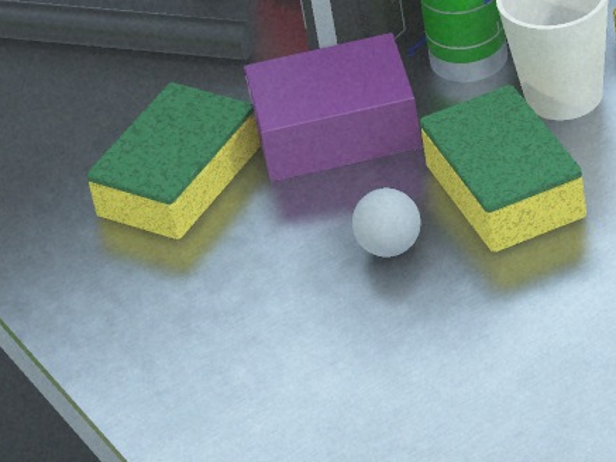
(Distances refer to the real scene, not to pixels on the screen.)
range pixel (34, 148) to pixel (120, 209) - 0.3 ft
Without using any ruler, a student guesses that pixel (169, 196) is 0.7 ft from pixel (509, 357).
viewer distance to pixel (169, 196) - 5.8 ft
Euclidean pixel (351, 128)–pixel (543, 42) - 0.4 ft
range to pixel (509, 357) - 5.5 ft
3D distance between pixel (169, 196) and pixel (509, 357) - 0.8 ft
